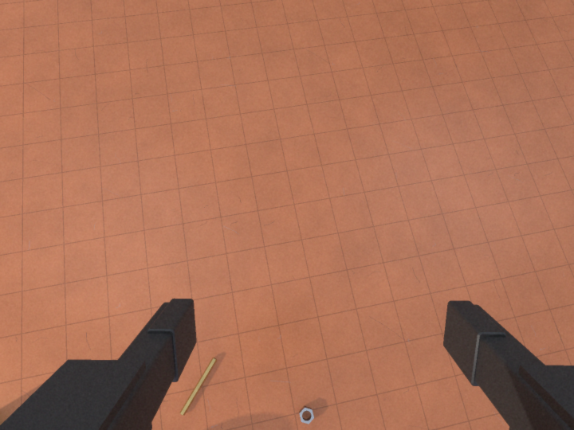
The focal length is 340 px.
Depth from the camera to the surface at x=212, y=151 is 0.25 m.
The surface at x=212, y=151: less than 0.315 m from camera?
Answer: Yes
